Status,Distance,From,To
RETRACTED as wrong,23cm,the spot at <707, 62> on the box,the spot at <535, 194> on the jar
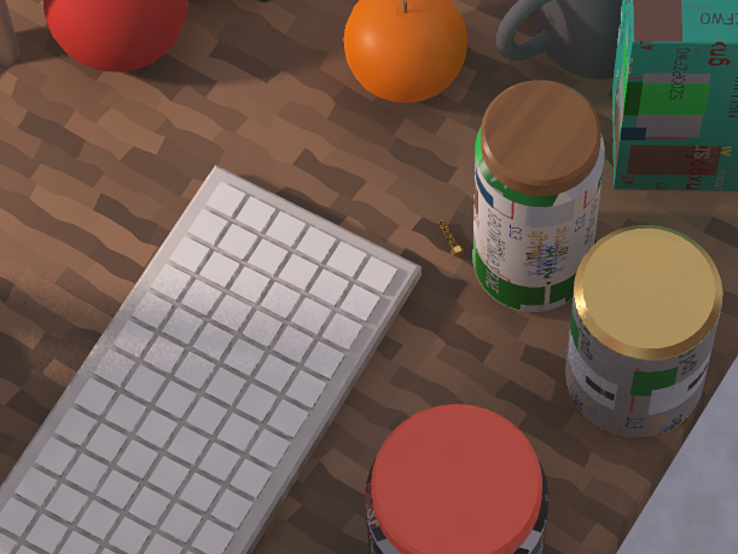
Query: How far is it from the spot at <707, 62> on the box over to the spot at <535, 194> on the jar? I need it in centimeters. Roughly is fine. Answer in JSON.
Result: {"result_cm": 11}
